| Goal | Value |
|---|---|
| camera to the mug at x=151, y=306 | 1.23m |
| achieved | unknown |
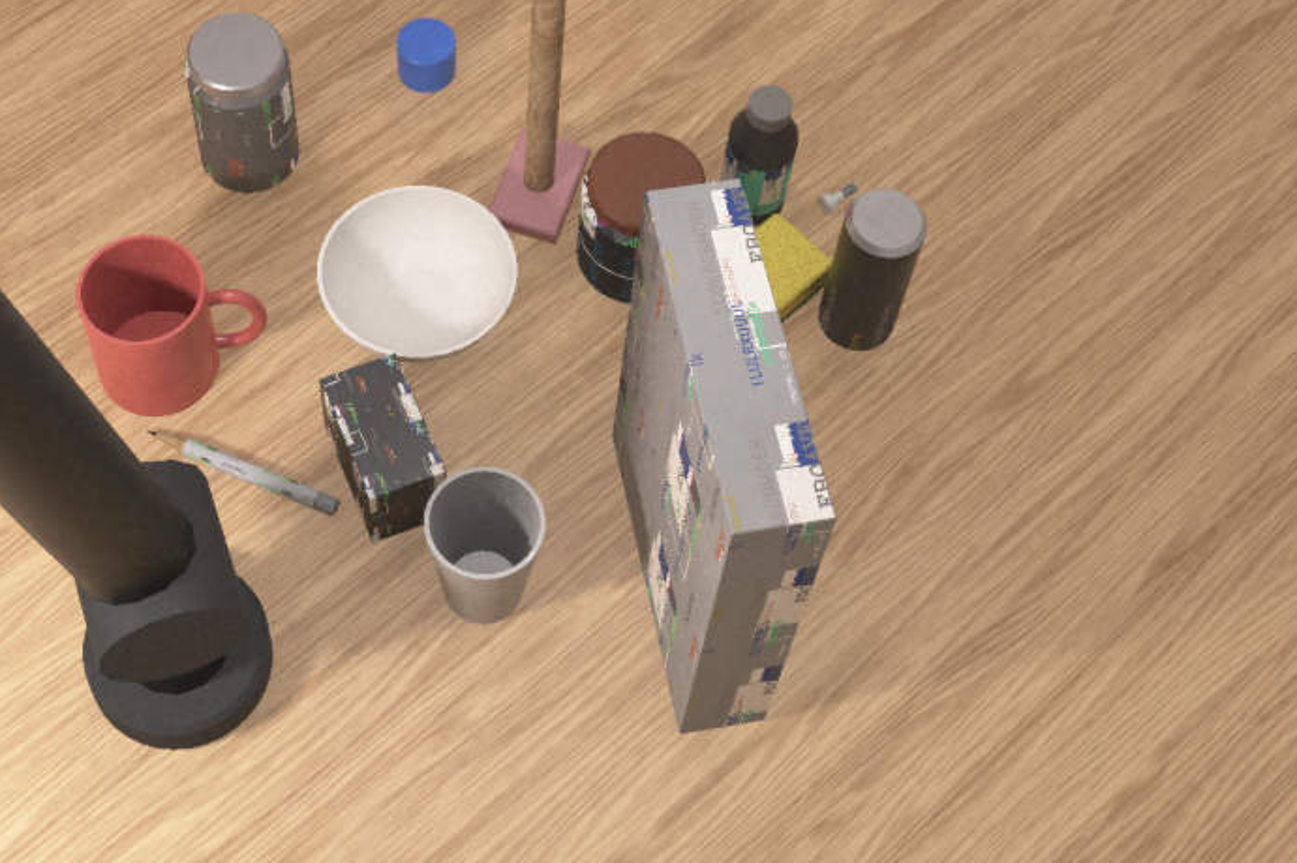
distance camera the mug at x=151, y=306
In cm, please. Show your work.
Actual size ≈ 11.4 cm
Edges: (91, 261), (214, 377)
Apparent size = √((214 − 91)² + (377 − 261)²) = 169 px
Focal length ≈ 2120 px
Distance = focal length × actual size / apparent size = 2120 × 11.4 / 169 = 143.0 cm
